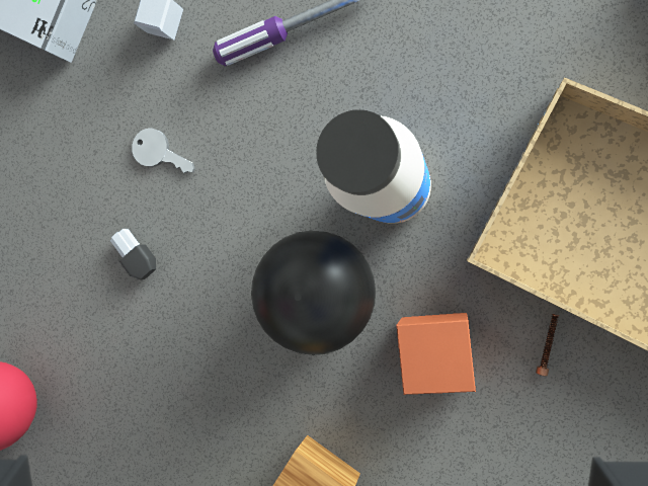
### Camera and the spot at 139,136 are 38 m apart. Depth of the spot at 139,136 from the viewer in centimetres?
It looks closer to 38.3 centimetres, so I'd double-check that 38 m.

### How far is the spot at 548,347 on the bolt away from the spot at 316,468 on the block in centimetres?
14.1 centimetres

